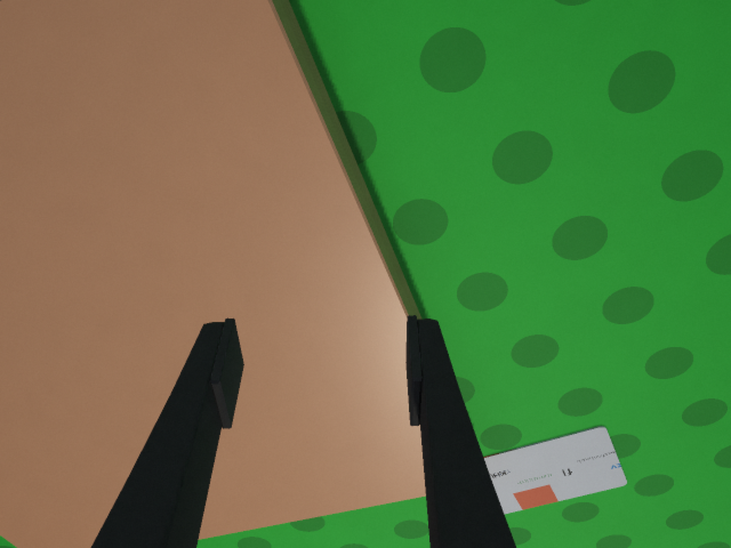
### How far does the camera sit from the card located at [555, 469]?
32.3 centimeters

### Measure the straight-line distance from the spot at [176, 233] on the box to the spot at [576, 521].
27.8 centimeters

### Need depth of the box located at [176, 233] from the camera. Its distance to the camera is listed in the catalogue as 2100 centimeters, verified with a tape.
Roughly 20.9 centimeters. The 2100 centimeters figure must have the wrong number or unit.

